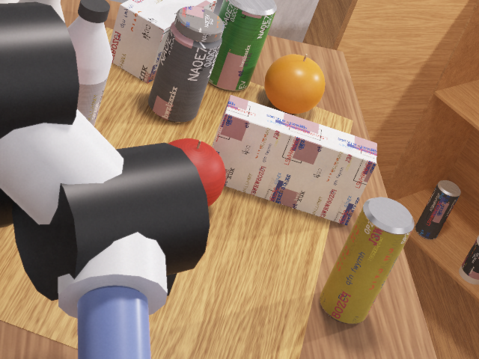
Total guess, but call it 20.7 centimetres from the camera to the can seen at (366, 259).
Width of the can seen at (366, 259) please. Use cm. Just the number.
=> 5.2
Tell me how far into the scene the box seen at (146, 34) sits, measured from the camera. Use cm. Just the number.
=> 132.2
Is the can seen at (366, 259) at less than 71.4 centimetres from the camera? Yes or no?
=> No.
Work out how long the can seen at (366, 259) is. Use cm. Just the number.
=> 13.9
